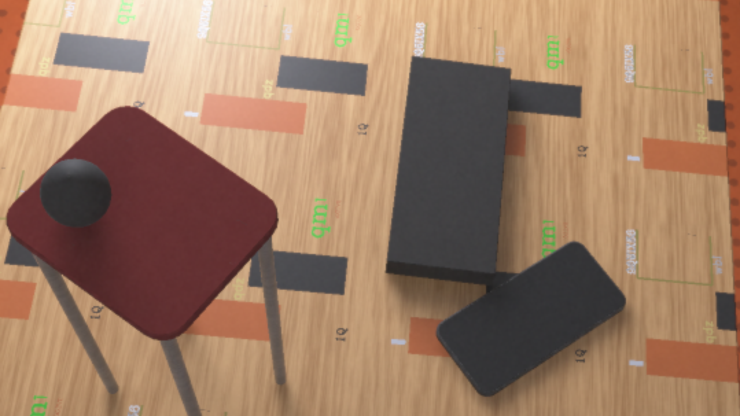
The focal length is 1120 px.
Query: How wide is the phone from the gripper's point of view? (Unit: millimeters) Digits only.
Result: 76
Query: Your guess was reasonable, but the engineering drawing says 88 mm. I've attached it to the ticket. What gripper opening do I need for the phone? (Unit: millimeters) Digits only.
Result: 88
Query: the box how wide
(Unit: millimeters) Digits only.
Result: 106
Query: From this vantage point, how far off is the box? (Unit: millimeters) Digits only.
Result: 1130
